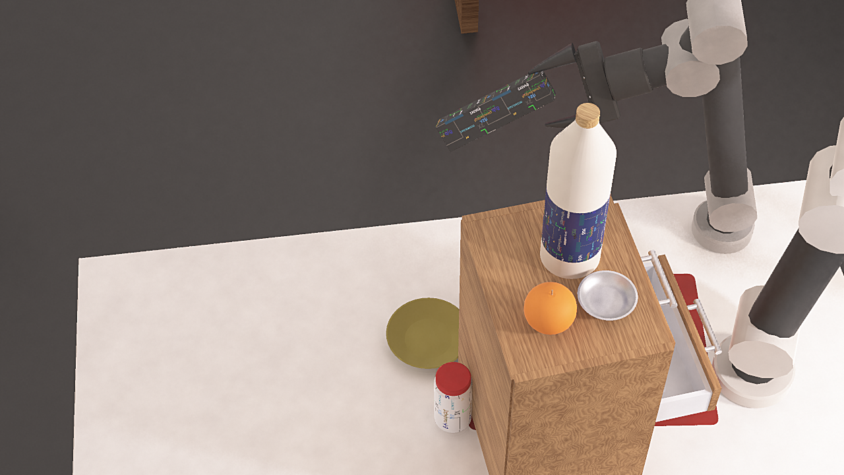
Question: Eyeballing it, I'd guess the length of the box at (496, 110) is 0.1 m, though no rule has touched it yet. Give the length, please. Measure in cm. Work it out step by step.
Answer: Distance from the camera ≈ 228.4 cm
Edges: (441, 136), (549, 82)
Apparent size = √((549 - 441)² + (136 - 82)²) = 121 px
Focal length ≈ 1370 px
True size = distance from the camera · apparent size / focal length = 228.4 · 121 / 1370 = 20.2 cm
